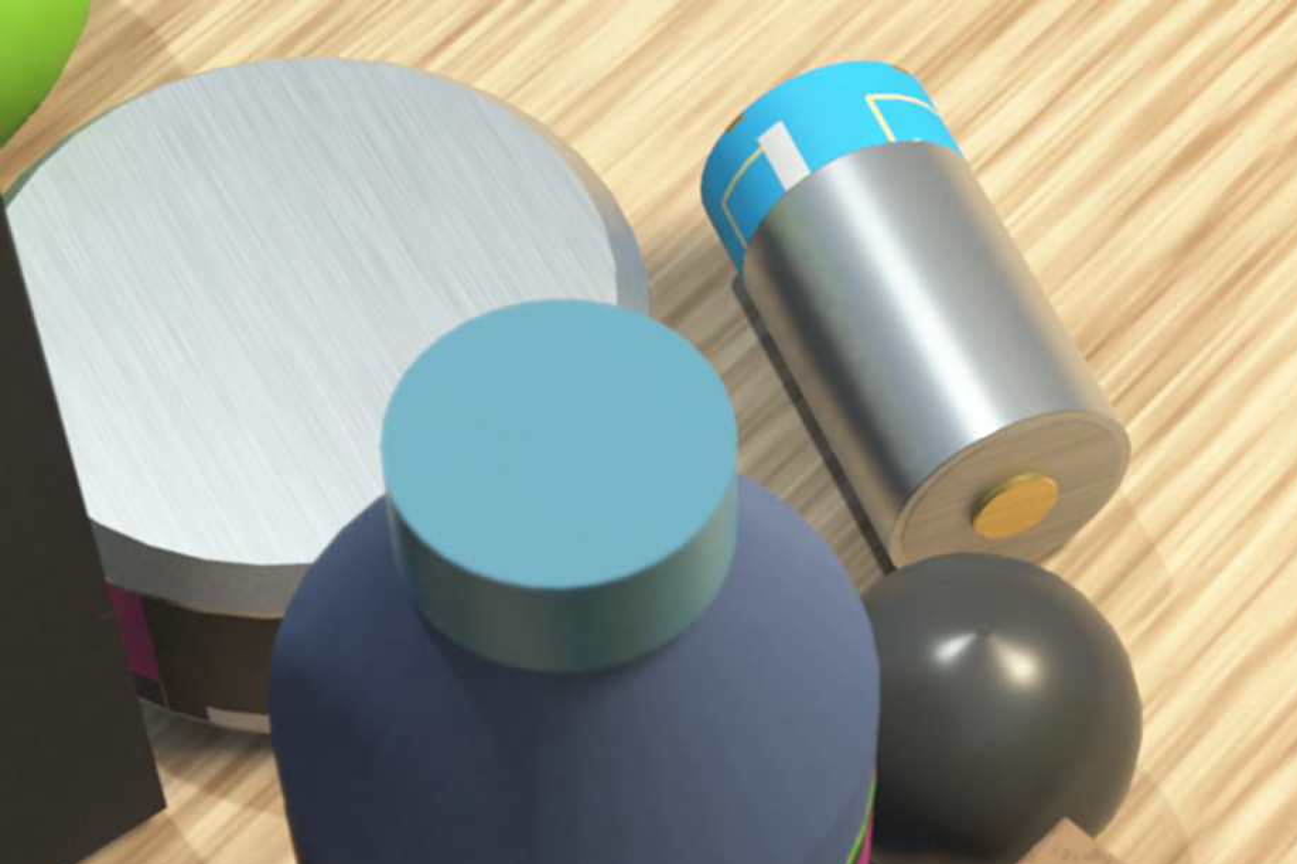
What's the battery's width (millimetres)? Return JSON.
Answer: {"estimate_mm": 32}
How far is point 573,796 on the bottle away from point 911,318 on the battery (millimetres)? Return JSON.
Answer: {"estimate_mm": 132}
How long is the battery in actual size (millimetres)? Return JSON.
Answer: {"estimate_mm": 68}
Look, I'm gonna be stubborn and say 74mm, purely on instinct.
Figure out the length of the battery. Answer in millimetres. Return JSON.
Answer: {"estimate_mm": 68}
